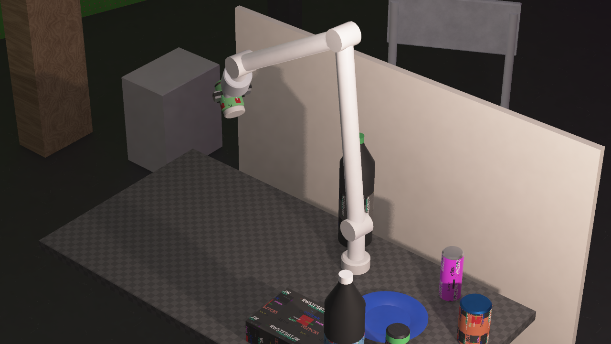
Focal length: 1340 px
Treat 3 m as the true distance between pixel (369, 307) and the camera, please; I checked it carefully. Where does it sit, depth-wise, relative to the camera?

3 m

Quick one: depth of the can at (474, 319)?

About 2.84 m

